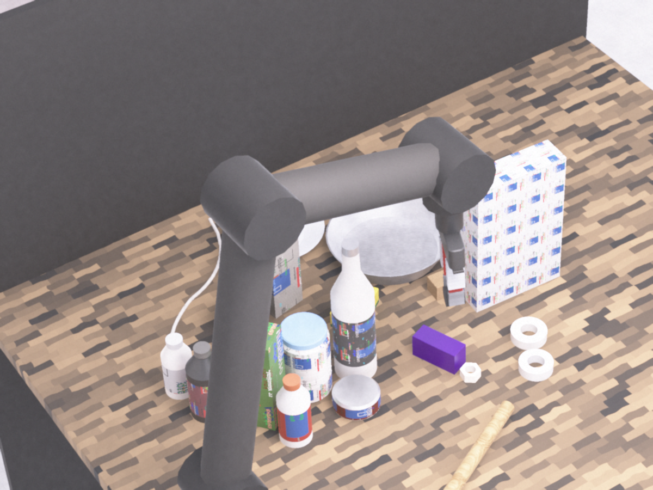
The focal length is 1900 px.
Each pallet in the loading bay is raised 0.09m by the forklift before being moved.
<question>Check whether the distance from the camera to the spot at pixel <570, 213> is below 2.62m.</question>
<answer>no</answer>
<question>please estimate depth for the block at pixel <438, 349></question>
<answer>~3.37m</answer>
